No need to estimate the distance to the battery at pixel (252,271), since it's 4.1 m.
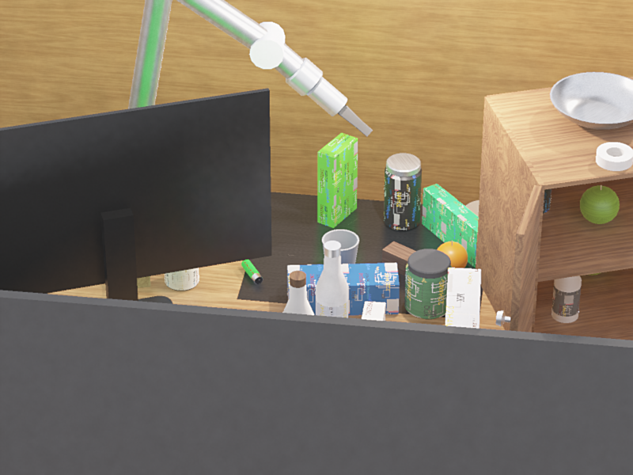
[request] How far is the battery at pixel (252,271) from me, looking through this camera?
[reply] 4.1 m
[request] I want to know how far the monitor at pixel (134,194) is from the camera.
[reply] 3.8 m
